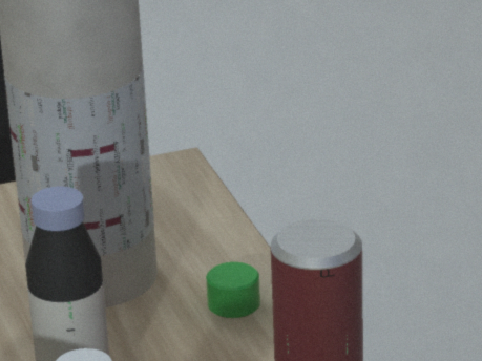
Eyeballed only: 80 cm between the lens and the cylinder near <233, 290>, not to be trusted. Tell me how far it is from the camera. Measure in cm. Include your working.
True span ≈ 3.4 cm
Edges: (207, 290), (259, 290)
Span in pixels = 259 − 207 = 52 px
Focal length ≈ 2170 px
Depth = focal length × true span / span in pixels = 2170 × 3.4 / 52 = 141.9 cm
